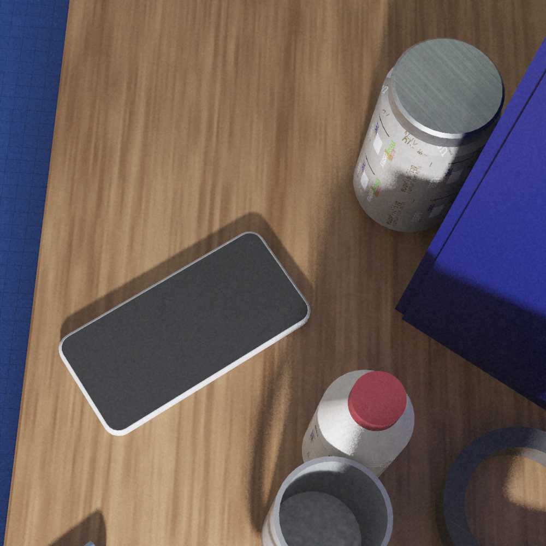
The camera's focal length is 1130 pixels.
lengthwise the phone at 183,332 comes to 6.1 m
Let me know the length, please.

That 6.1 m doesn't fit this picture. I'd estimate 6.1 inches.

